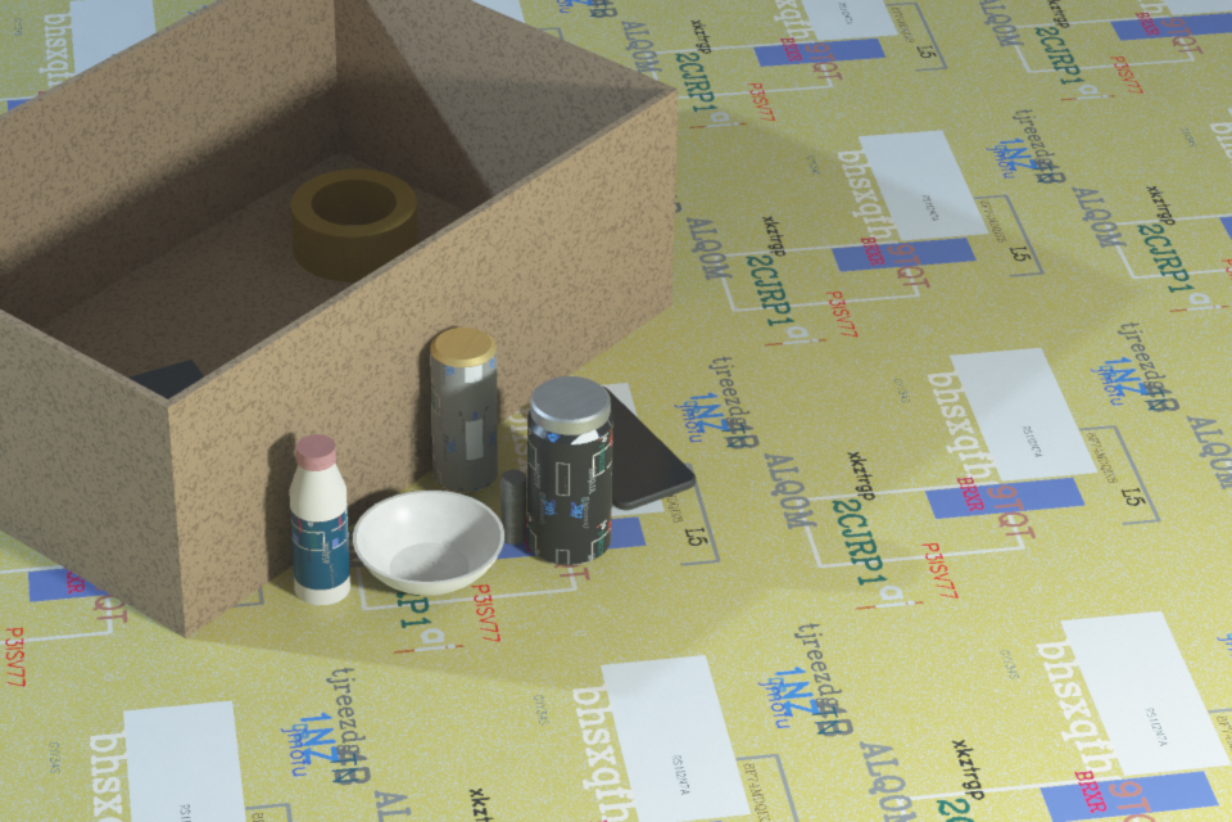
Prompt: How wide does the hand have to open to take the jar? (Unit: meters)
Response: 0.07 m

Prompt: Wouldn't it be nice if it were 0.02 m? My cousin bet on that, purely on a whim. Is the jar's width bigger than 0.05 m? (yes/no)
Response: yes

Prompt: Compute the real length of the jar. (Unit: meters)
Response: 0.15 m

